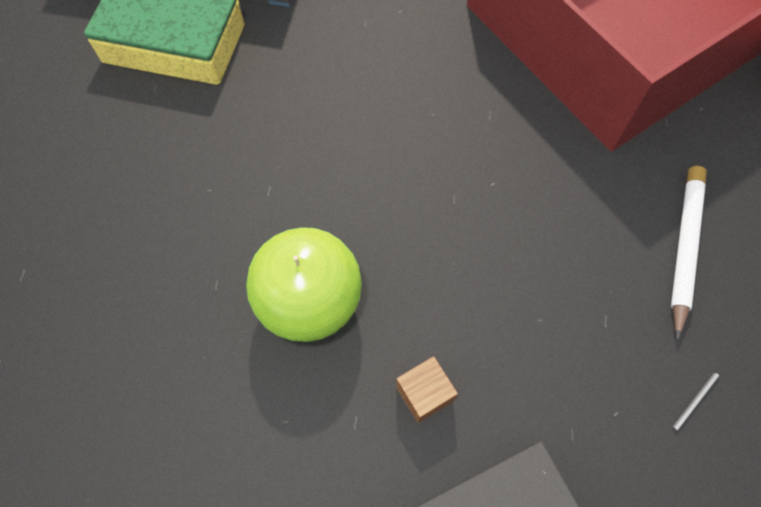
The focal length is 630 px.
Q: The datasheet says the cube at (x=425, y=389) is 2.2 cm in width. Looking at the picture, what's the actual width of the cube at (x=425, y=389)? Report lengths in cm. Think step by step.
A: Actual size ≈ 2.2 cm (from the question)
So the width is 2.2 cm.
